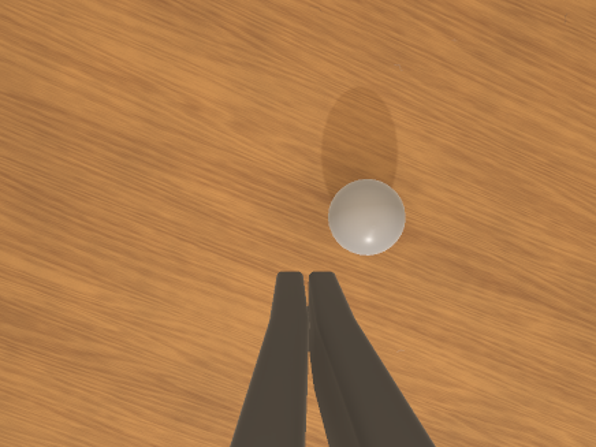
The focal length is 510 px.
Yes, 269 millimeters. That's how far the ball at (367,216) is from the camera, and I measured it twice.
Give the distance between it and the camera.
That's 269 millimeters.
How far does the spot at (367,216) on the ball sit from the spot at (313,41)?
102 millimeters
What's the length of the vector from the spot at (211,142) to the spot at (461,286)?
Straight line: 179 millimeters.
